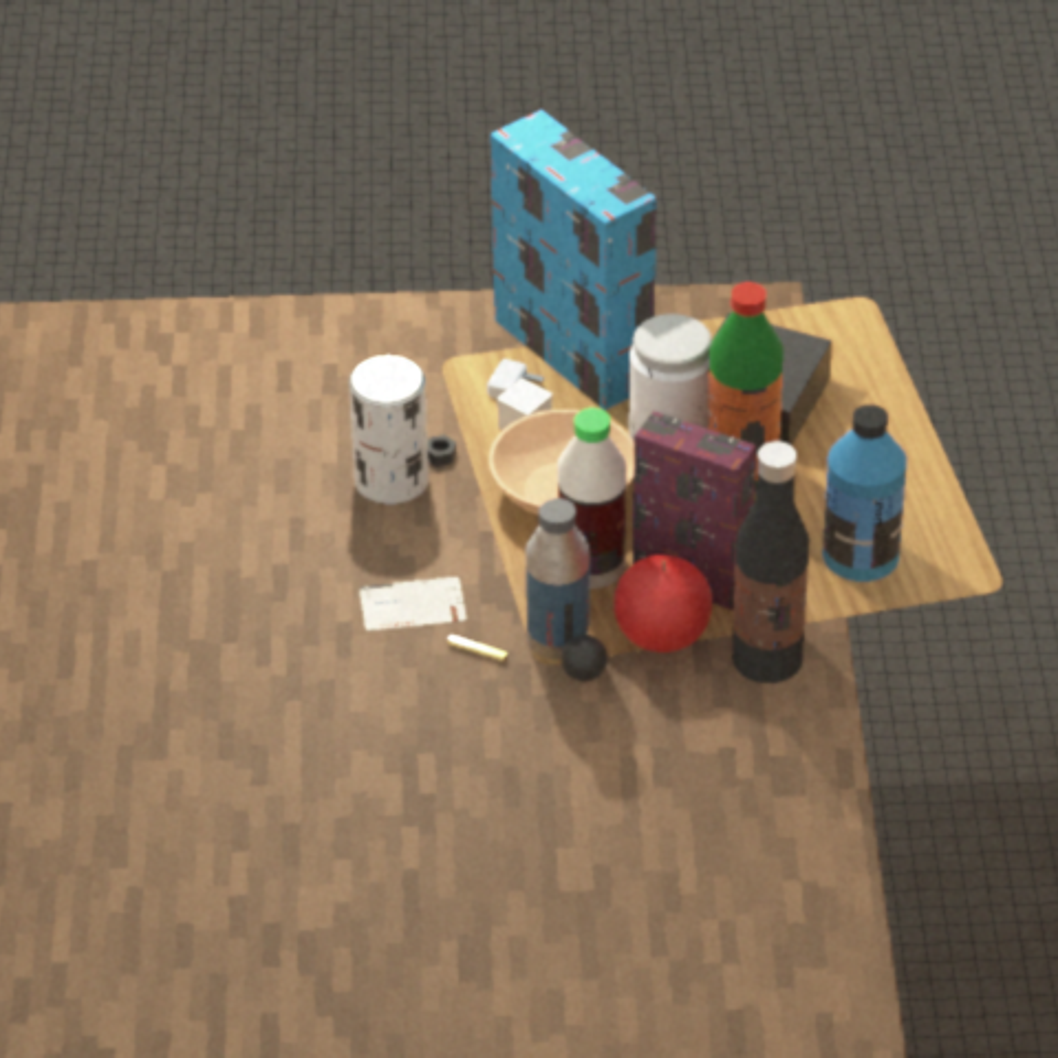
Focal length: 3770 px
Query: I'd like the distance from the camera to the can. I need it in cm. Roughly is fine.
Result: 327 centimetres
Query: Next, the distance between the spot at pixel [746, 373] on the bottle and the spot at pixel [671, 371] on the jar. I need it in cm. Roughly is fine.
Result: 7 centimetres
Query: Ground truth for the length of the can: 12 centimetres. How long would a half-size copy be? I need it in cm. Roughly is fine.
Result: 6 centimetres
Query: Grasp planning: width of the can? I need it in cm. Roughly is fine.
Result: 6 centimetres
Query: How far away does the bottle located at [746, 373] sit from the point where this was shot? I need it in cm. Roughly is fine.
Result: 296 centimetres
